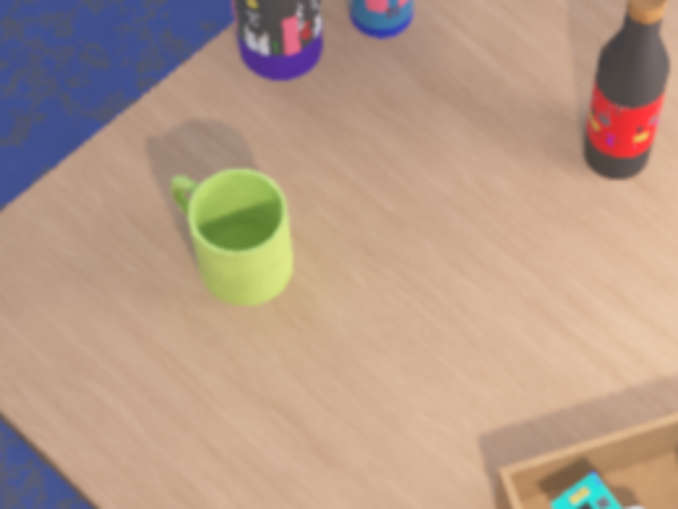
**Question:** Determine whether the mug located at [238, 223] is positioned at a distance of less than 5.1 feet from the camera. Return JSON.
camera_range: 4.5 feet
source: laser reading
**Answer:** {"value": true}

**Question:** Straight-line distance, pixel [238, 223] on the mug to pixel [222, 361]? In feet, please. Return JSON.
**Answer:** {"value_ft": 0.4}

